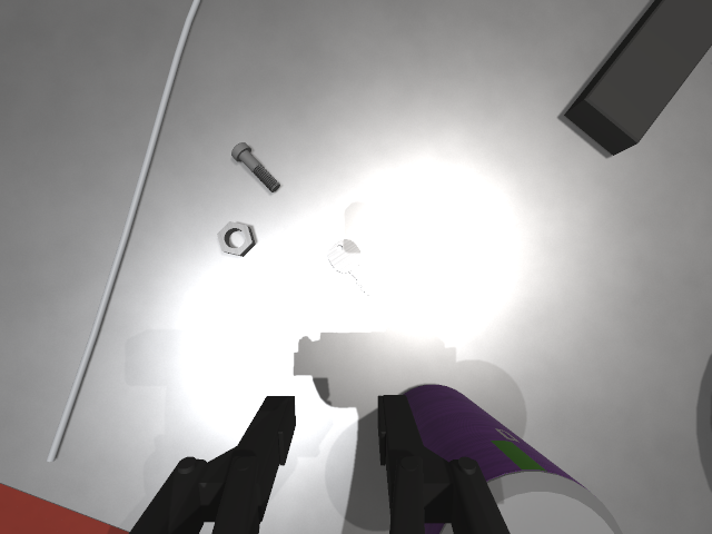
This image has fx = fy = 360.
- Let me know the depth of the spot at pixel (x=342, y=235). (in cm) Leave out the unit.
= 23.6
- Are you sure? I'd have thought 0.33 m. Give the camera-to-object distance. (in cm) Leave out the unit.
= 23.6
